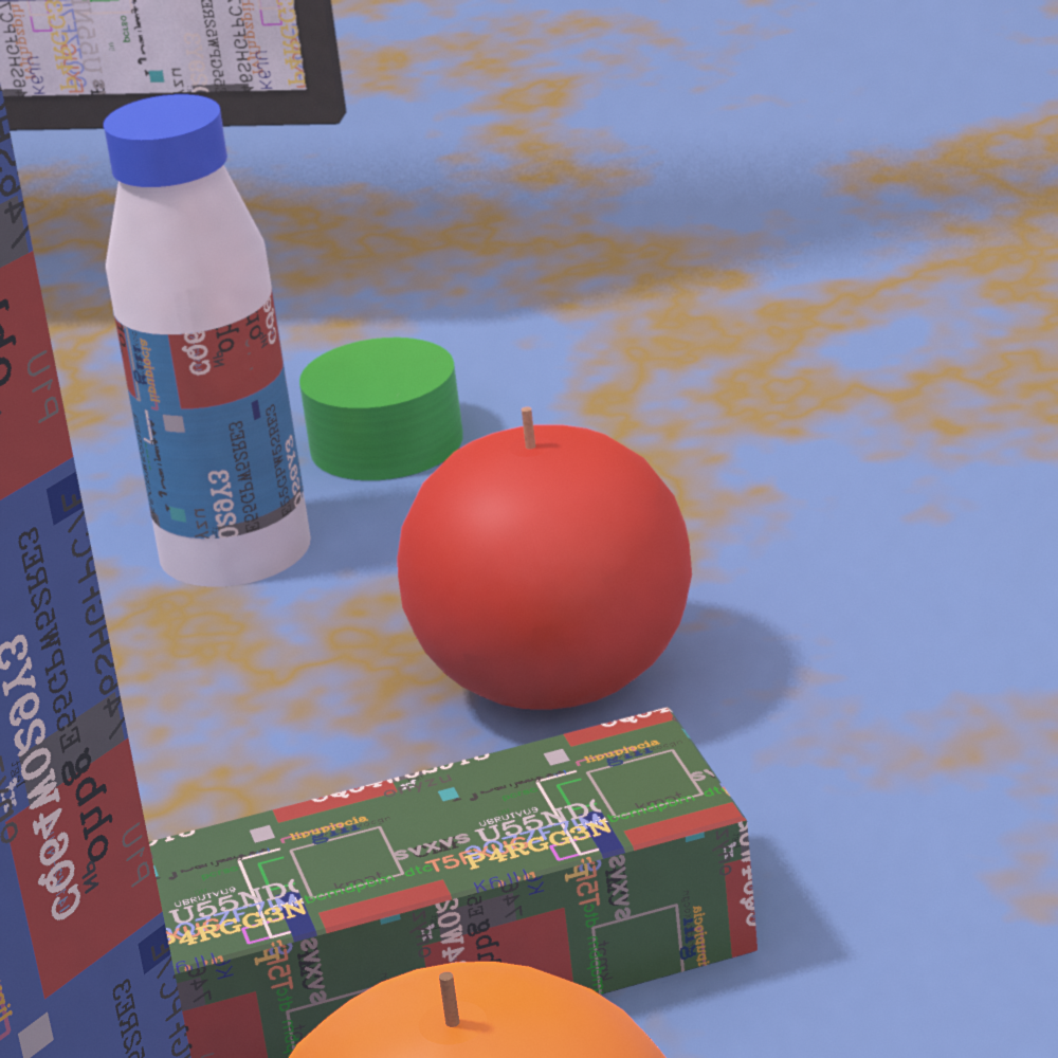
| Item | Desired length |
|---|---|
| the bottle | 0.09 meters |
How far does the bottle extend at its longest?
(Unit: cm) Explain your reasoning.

Depth ≈ 82.8 cm
Opposite edges: (158, 96), (239, 584)
Size in pixels = √((239 - 158)² + (584 - 96)²) = 495 px
Focal length ≈ 3130 px
Physical size = depth × size in pixels / focal length = 82.8 × 495 / 3130 = 13.1 cm
